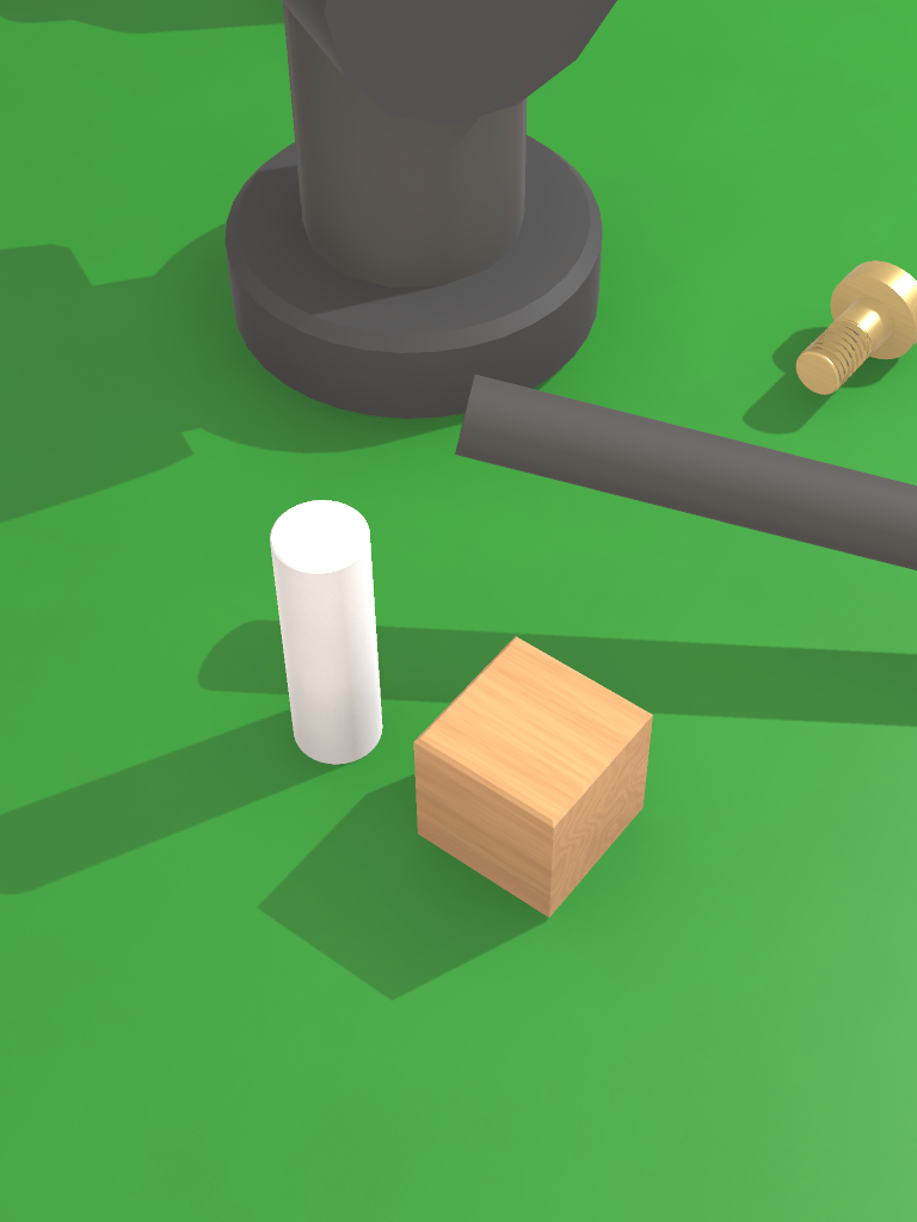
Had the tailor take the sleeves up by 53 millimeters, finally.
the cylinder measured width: 23 millimeters.
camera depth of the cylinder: 481 millimeters.
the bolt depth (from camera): 603 millimeters.
